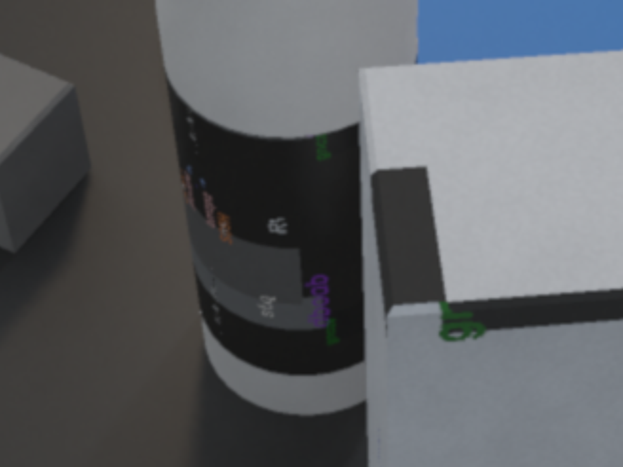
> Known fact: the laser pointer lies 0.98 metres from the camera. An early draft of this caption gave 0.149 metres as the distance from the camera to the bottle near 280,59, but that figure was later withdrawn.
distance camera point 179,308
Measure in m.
0.394 metres
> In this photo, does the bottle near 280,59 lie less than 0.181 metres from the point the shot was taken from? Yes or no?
no
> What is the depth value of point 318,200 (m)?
0.318 metres
